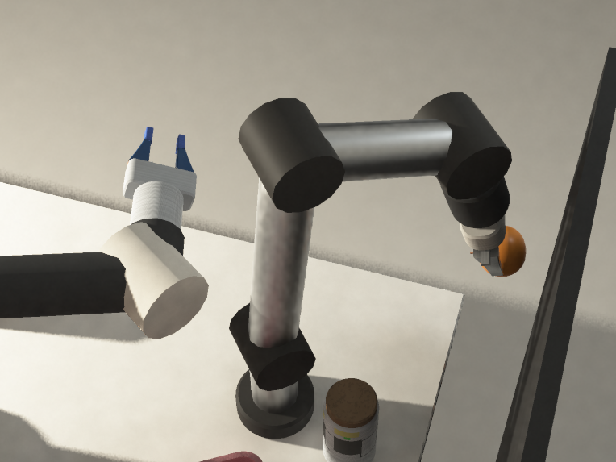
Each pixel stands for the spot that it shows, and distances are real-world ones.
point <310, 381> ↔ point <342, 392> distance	0.14 meters
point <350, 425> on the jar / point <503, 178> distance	0.36 meters
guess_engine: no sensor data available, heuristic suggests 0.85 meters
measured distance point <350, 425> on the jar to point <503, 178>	0.36 meters
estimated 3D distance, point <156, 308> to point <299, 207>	0.28 meters
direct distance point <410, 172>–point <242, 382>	0.48 meters
